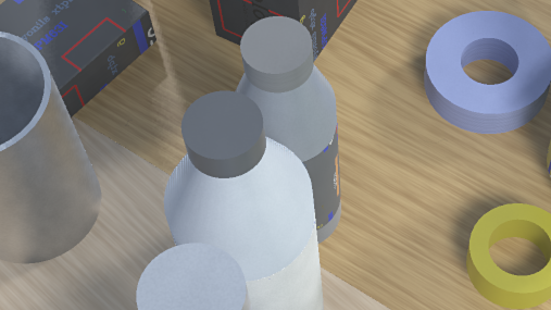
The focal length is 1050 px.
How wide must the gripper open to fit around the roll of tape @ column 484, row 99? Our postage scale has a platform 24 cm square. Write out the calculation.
Depth ≈ 57.6 cm
Edge pixels: (425, 63), (550, 81)
Size in the image = √((550 − 425)² + (81 − 63)²) = 126 px
True size = depth × size in the image ÷ focal length = 57.6 × 126 ÷ 1050 = 6.9 cm
